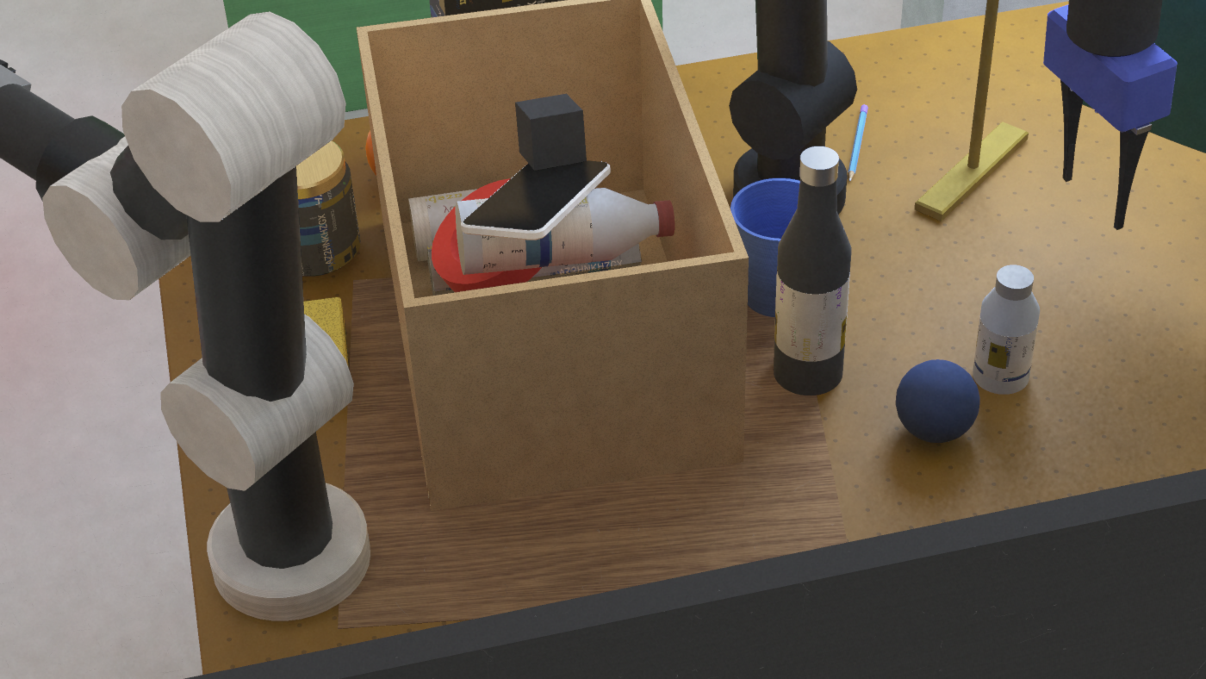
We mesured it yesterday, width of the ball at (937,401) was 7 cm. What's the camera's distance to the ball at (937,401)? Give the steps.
True size ≈ 7.0 cm (your figure)
Opposite edges: (897, 411), (978, 391)
Size in pixels = sqrt((978 - 897)^2 + (411 - 391)^2) = 83 px
Focal length ≈ 1960 px
Depth = focal length * true size / size in pixels = 1960 * 7.0 / 83 = 165.3 cm
